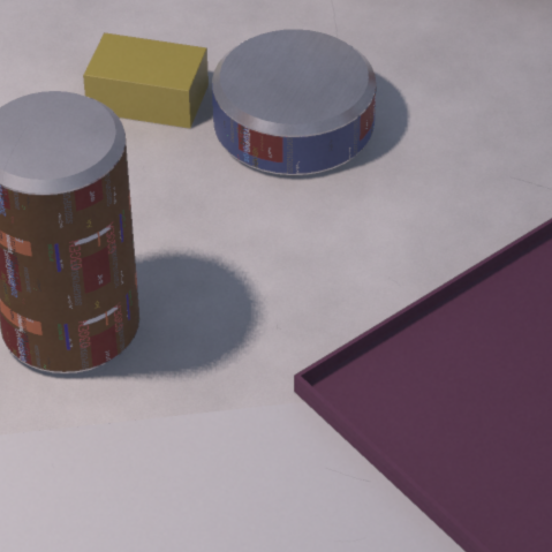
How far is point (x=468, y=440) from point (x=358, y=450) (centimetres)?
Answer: 5 cm
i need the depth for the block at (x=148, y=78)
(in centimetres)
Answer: 100 cm
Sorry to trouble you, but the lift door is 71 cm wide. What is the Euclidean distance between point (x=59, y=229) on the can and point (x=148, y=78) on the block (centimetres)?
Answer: 20 cm
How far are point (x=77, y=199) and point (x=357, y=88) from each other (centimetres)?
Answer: 22 cm
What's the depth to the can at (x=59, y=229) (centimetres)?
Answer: 82 cm
